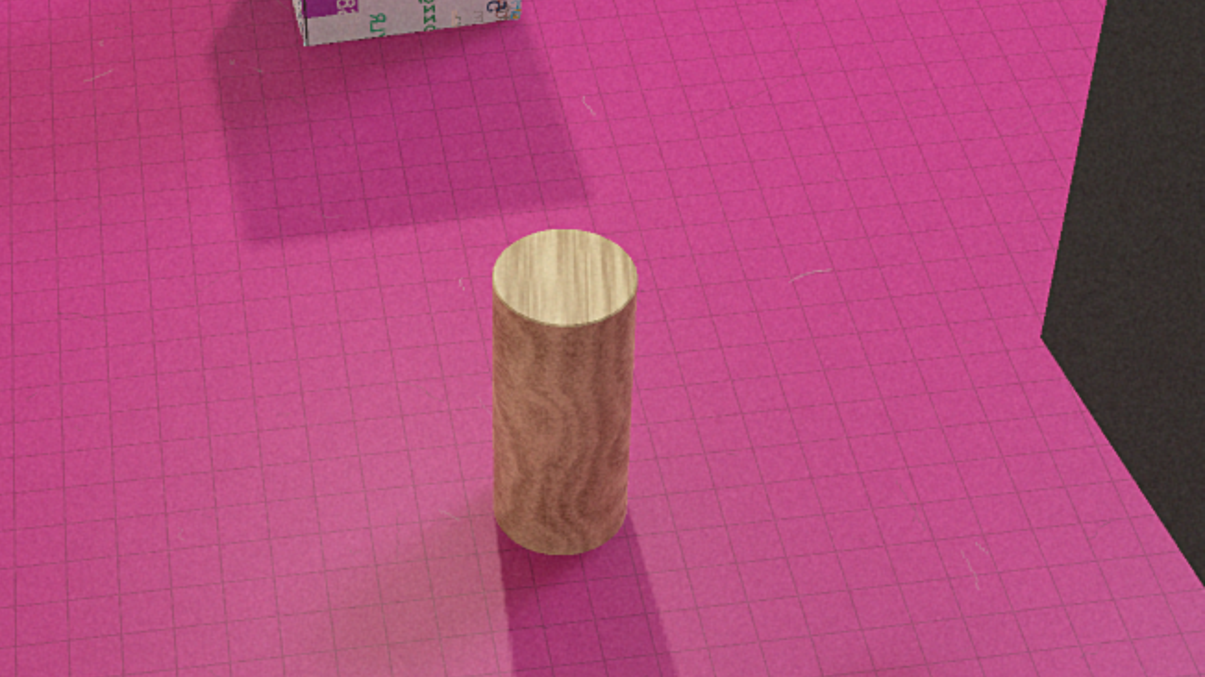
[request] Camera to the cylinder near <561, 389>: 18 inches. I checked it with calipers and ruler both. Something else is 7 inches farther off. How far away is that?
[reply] 25 inches
